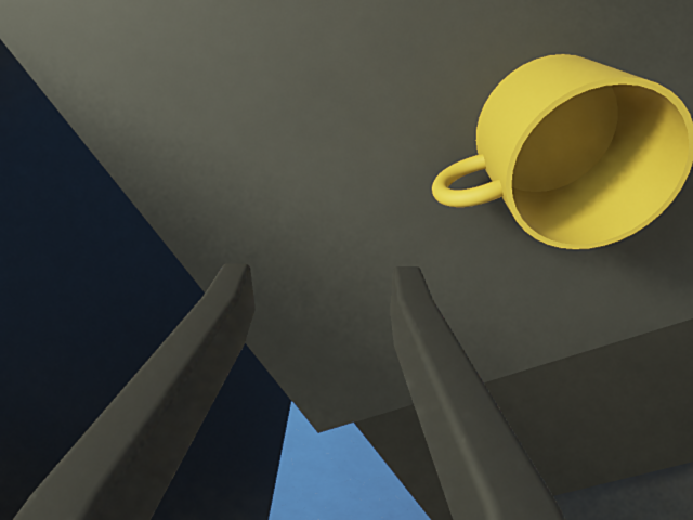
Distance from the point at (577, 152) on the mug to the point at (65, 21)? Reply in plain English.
The distance is about 34 centimeters.

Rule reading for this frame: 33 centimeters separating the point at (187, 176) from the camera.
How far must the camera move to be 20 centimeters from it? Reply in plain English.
That would be 13 centimeters.

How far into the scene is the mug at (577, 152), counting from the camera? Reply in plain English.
That's 30.3 centimeters.

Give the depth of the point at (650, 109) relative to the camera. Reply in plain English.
24.7 centimeters.

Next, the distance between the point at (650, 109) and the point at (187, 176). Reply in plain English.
29.2 centimeters

